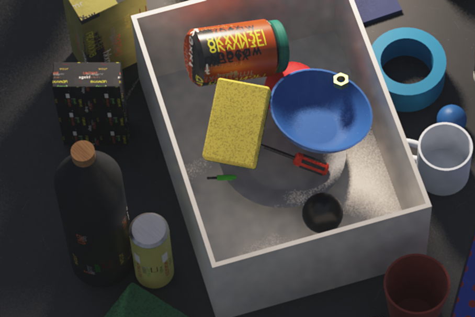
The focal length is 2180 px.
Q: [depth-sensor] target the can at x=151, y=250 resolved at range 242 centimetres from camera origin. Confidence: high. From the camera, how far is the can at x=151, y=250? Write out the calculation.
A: Distance from the camera ~ 242.0 cm (from the question)
So the depth is 242.0 cm.
